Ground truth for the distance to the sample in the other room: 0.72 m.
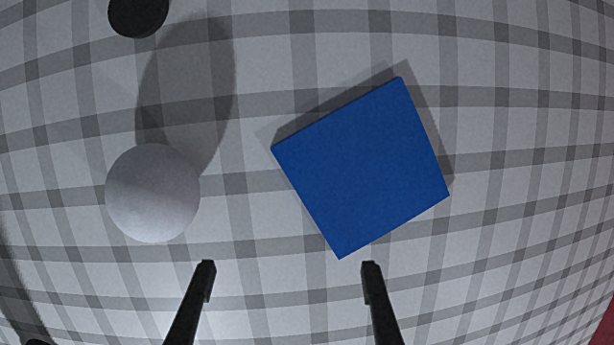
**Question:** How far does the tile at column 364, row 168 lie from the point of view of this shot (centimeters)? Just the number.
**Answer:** 21.2

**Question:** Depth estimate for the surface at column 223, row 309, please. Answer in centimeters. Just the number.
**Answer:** 24.5

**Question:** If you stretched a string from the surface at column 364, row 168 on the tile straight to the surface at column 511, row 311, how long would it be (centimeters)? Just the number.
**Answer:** 27.2

